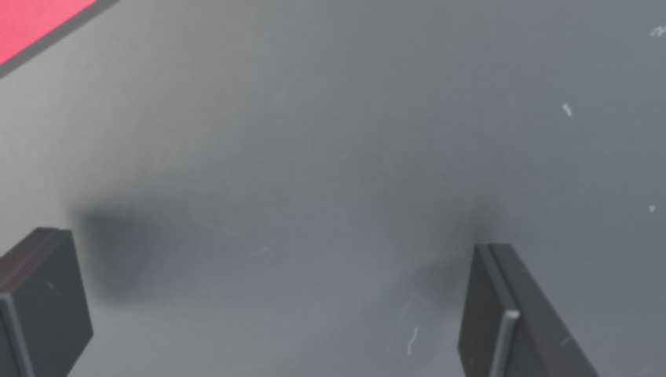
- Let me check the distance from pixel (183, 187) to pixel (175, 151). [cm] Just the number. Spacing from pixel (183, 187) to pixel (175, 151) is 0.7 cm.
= 0.7
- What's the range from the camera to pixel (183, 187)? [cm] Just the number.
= 9.2
